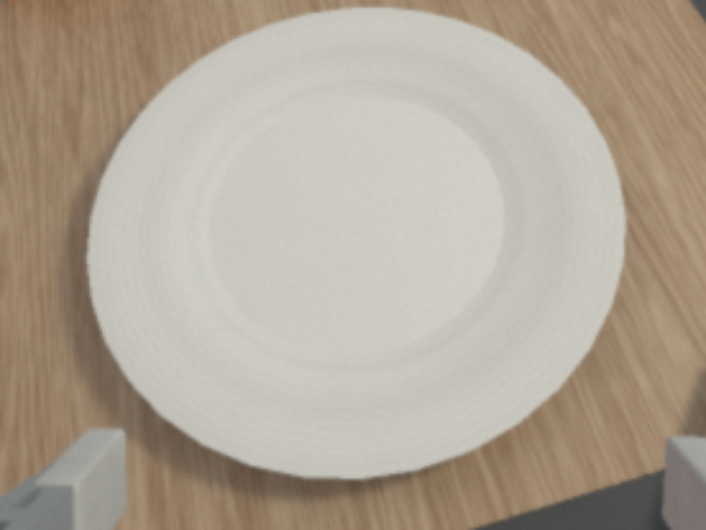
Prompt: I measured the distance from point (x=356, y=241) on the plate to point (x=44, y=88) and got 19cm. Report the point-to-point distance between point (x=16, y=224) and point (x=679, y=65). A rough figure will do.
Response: 32cm

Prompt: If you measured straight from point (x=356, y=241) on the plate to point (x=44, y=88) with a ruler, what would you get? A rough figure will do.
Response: No need to estimate: it's 19cm.

